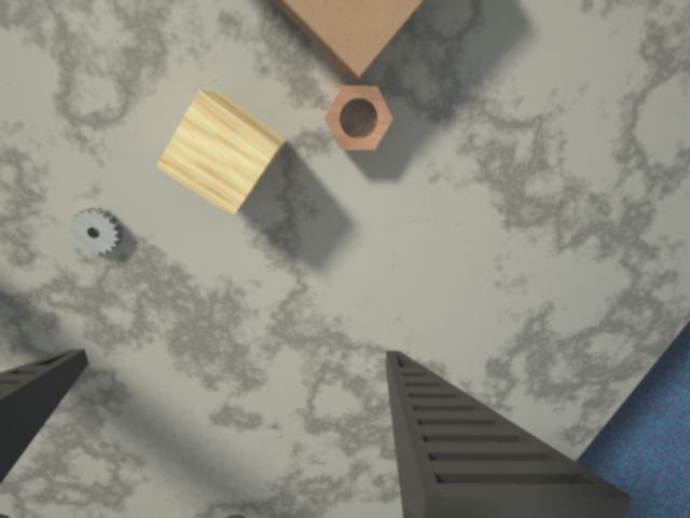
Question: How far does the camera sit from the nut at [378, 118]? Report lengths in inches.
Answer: Approximately 8 inches.

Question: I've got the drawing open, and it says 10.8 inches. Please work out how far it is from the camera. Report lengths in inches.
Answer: From what you told me, 10.8 inches.

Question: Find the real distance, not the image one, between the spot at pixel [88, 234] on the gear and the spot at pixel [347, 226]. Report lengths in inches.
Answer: I get 8.3 inches.

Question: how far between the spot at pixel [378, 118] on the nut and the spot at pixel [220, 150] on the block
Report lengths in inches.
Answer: I get 4.5 inches.

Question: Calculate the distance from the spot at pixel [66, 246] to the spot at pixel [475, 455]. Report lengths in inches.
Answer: It comes to 14 inches.

